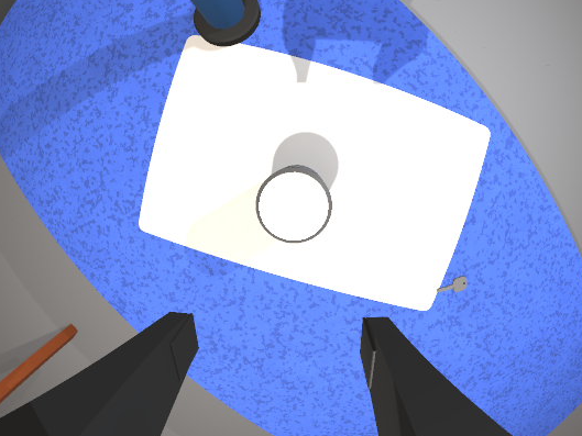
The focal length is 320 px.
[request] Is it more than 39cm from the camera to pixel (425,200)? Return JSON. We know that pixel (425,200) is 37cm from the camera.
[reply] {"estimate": false}
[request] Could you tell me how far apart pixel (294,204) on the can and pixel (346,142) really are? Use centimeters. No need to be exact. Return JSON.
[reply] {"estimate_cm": 13}
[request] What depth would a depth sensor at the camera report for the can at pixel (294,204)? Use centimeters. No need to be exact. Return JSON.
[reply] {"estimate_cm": 28}
